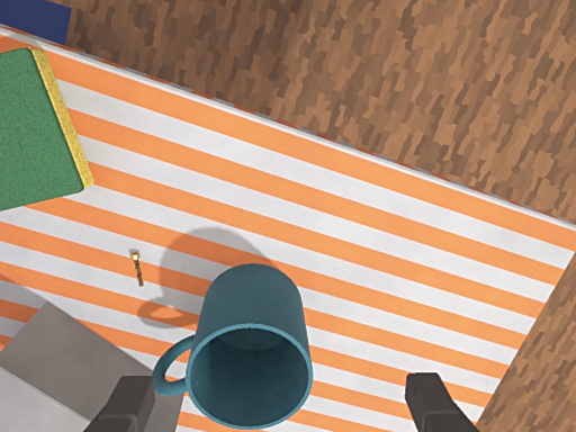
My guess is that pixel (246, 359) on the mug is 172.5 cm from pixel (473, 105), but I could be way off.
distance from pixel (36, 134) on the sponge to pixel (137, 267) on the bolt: 12.2 cm.
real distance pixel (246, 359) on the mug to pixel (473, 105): 104.6 cm.
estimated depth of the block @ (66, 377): 32.6 cm.
